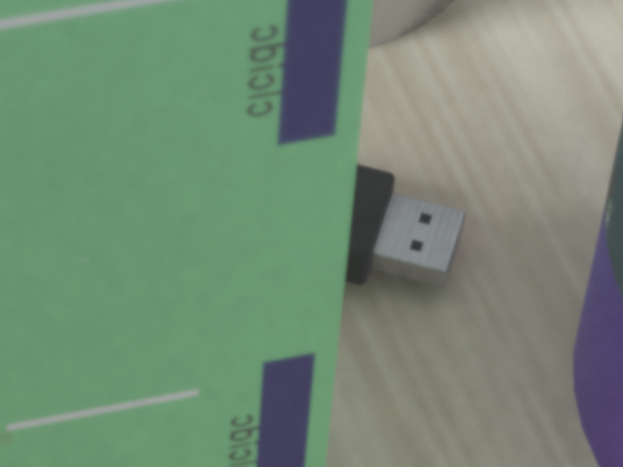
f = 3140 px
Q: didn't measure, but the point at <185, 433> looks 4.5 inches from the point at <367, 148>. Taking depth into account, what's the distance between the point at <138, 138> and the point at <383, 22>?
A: 6.3 inches.
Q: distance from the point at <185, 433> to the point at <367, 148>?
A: 4.1 inches.
